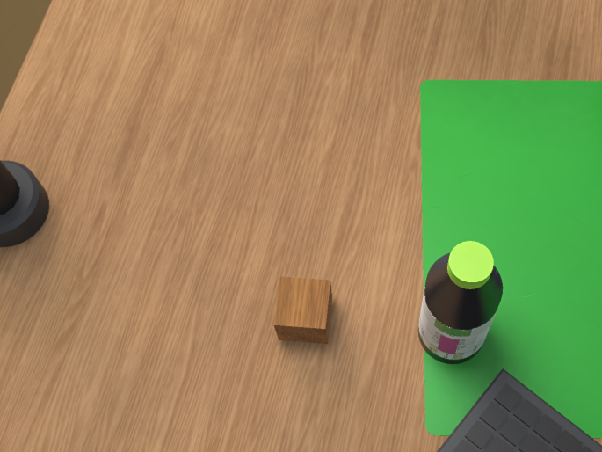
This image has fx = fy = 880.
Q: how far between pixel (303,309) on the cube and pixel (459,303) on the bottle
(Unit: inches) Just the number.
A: 5.7
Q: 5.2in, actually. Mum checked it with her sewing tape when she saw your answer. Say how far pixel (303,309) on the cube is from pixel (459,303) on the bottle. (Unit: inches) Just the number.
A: 5.2
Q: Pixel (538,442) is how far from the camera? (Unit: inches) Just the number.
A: 24
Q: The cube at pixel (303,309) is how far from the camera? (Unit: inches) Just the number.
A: 25.2
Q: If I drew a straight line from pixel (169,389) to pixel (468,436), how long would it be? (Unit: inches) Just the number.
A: 8.8
